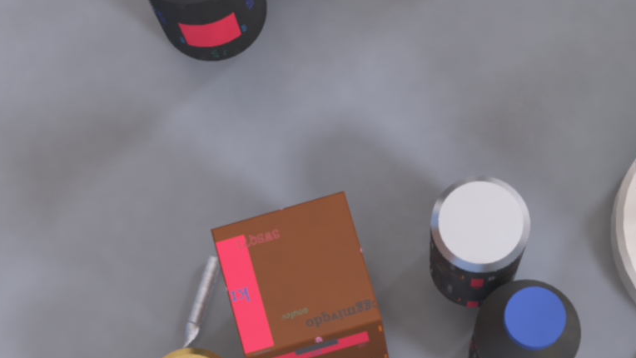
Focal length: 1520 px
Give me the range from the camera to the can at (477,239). 81.4 cm
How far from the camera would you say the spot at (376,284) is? 94.8 cm
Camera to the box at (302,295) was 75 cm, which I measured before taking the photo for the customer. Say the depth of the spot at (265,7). 98.1 cm
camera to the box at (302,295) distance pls 75 cm
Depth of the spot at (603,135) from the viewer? 96.5 cm
